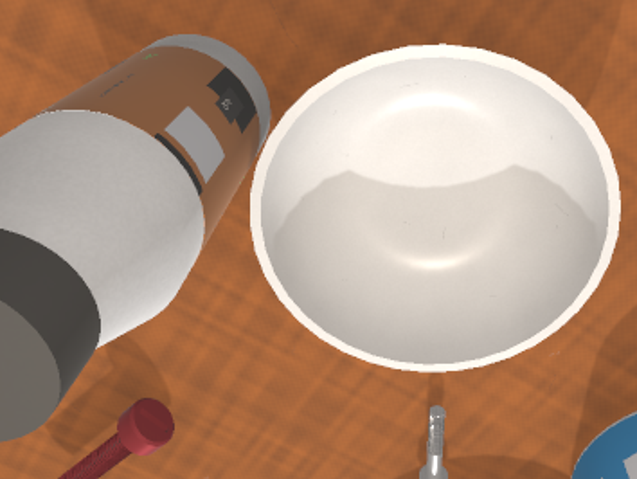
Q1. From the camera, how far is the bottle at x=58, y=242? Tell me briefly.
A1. 4.1 in from the camera.

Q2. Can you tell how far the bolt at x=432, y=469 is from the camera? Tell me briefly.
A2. 9.7 in or so.

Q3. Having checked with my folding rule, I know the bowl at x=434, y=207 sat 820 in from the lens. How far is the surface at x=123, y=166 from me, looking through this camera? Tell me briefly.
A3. The surface at x=123, y=166 sits about 4.6 in away.

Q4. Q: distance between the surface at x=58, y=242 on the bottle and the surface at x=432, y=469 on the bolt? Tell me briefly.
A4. 7.4 in

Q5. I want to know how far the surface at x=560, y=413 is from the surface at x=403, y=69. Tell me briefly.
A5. About 5.9 in.

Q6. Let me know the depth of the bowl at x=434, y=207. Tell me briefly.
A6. It looks closer to 7.7 in, so I'd double-check that 820 in.

